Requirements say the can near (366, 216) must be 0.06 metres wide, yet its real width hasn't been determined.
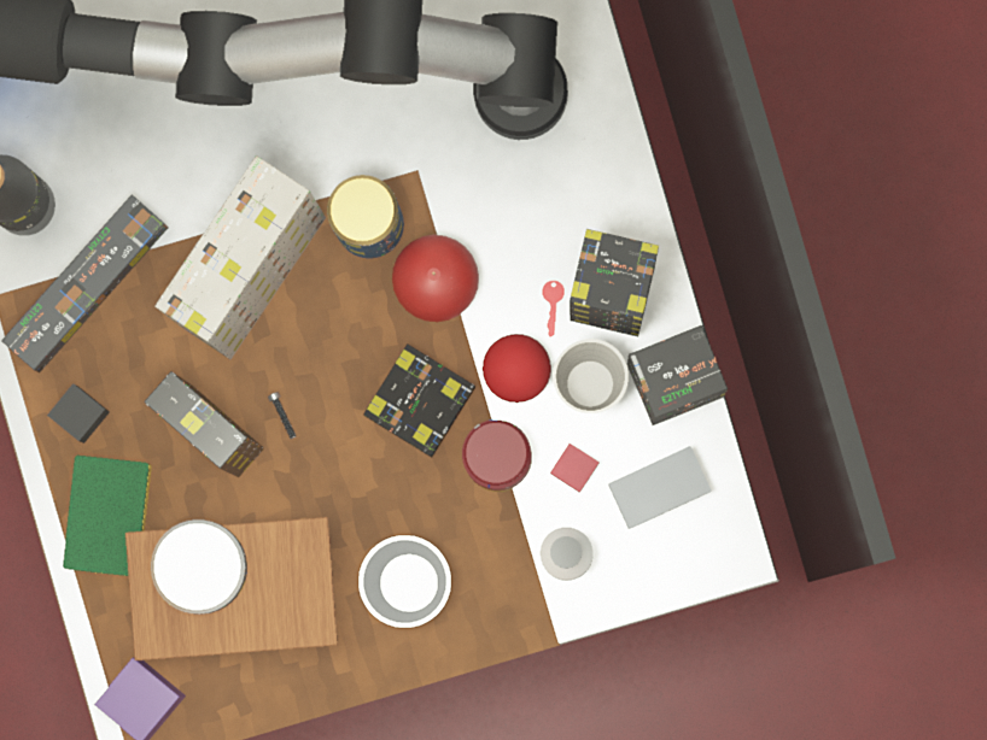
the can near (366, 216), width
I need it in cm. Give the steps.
Depth: about 337.8 cm
Edge pixels: (334, 232), (395, 201)
Span in pixels = sqrt((395 - 334)^2 + (232 - 201)^2) = 68 px
Focal length: about 3640 px
Physical span = depth * span in pixels / focal length = 337.8 * 68 / 3640 = 6.3 cm
